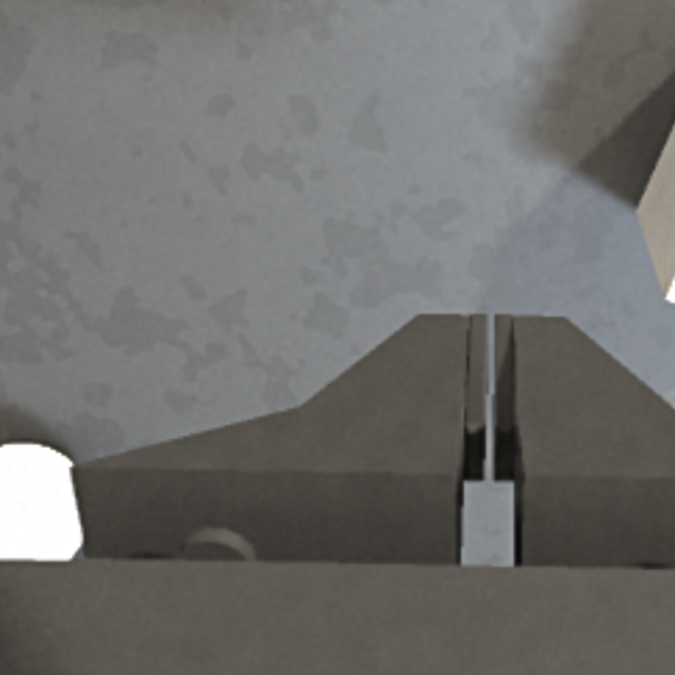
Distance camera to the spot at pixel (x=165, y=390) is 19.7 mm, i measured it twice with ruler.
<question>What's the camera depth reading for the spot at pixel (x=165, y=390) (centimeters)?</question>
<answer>About 19.7 centimetres, going by the photo. Is 19.7 mm a typo?</answer>
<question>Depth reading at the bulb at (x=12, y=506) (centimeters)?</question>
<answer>Depth: 18.7 centimetres.</answer>
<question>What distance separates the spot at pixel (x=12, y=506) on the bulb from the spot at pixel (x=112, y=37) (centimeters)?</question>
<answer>About 7.6 centimetres apart.</answer>
